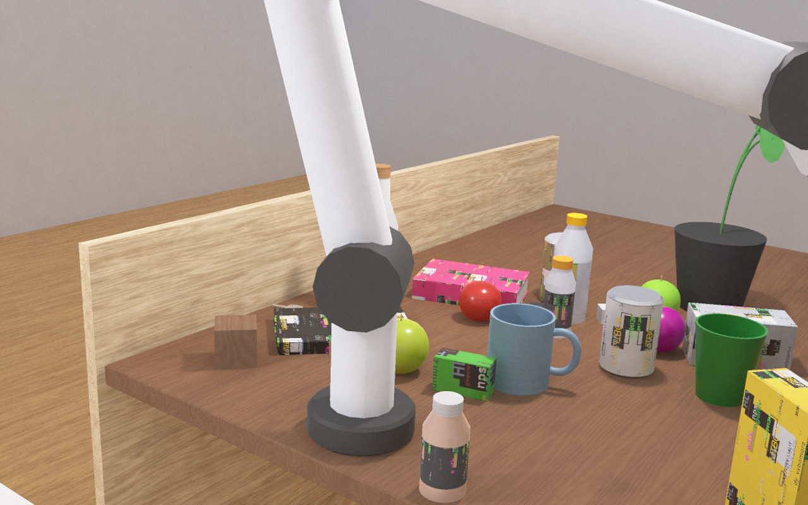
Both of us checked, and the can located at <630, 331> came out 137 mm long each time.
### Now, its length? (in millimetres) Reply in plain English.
137 millimetres.

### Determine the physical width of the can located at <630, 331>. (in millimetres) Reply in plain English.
80 millimetres wide.

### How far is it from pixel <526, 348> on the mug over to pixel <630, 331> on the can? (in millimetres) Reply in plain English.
I get 175 millimetres.

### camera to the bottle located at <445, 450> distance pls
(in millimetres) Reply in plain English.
The camera is 944 millimetres from the bottle located at <445, 450>.

